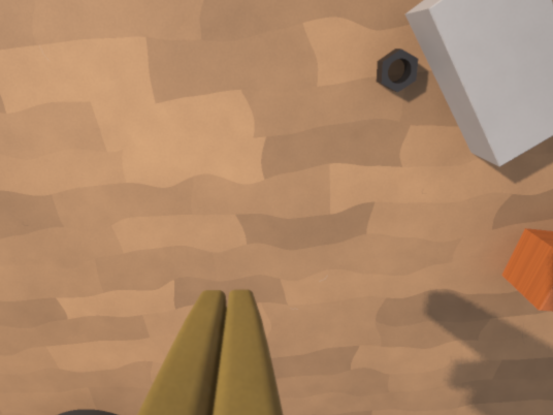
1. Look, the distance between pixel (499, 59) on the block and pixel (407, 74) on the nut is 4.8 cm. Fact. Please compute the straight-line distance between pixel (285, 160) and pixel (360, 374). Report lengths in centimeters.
23.2 cm
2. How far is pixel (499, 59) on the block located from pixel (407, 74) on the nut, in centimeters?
Straight line: 4.8 cm.
